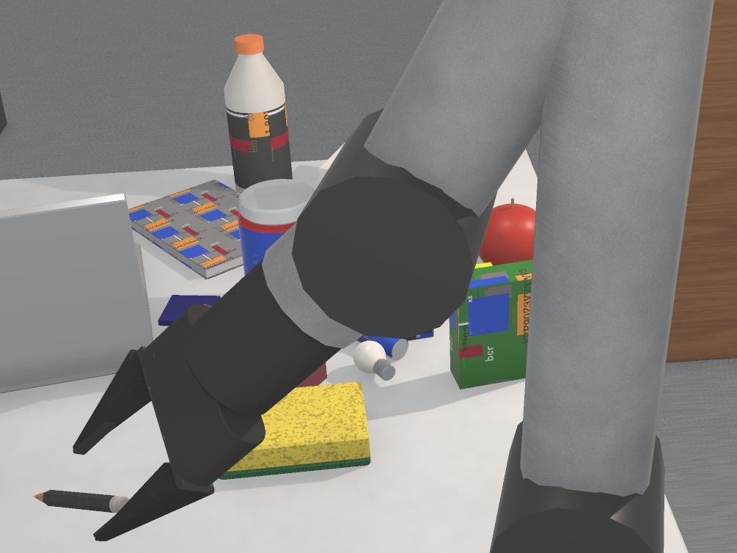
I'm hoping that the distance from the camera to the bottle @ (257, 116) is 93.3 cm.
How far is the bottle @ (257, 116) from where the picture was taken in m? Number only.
1.222
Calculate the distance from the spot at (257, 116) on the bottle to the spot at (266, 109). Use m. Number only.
0.013
